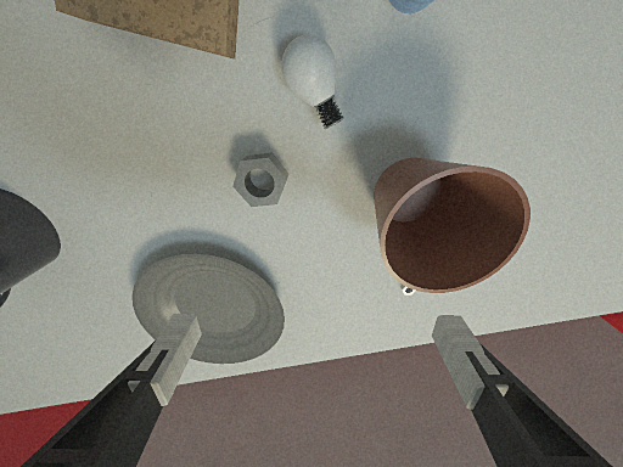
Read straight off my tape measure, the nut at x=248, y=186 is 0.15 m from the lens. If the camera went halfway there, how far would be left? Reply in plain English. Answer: It works out to 0.075 m.
